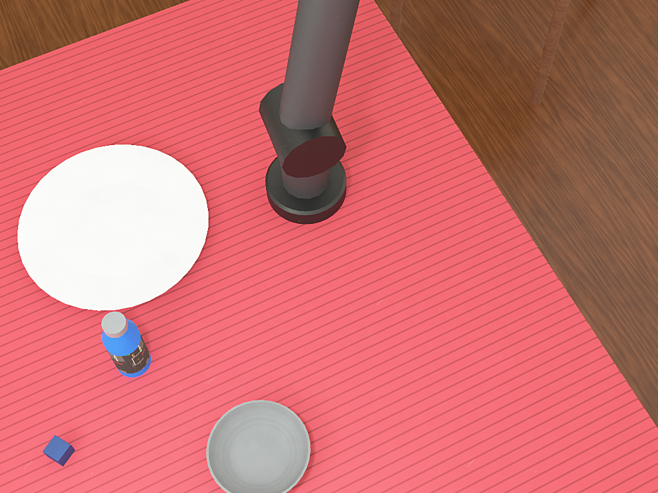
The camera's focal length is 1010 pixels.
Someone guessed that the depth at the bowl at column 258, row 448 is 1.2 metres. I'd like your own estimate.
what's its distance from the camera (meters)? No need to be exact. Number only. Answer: 1.3
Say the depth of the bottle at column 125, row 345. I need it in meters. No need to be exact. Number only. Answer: 1.3
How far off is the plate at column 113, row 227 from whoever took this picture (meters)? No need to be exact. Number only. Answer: 1.5
